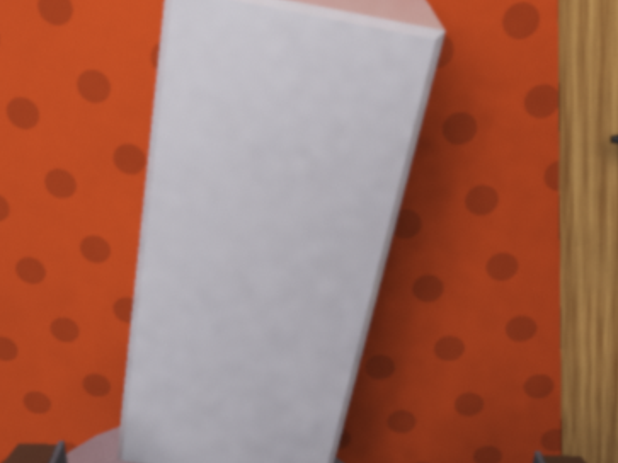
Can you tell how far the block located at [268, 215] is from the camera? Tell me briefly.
0.13 m.
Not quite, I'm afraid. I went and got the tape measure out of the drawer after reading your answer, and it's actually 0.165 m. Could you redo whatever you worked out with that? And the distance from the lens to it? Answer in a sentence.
It's 0.165 m away.
